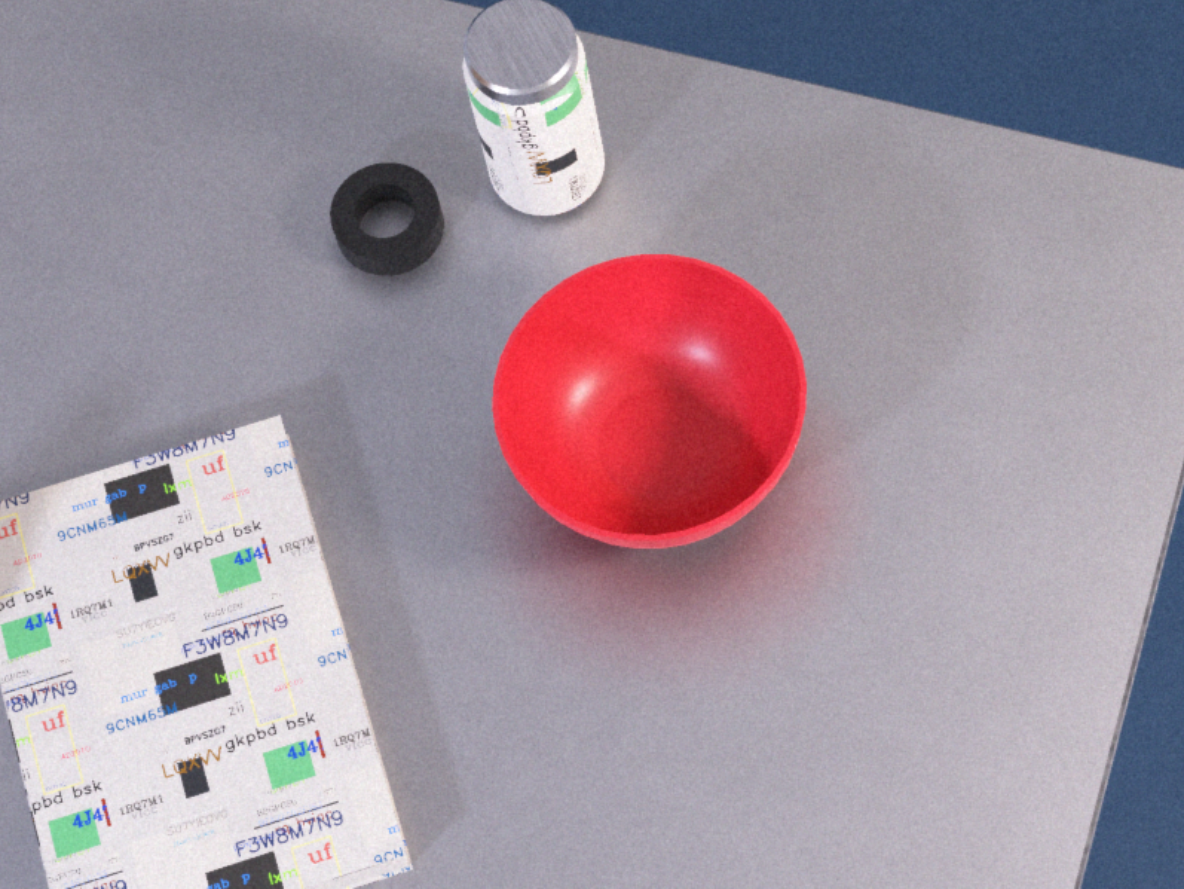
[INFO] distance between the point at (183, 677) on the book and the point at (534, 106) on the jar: 0.33m
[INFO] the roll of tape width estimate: 0.06m
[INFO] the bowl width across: 0.15m
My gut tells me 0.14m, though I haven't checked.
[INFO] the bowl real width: 0.15m
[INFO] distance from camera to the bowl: 1.81m
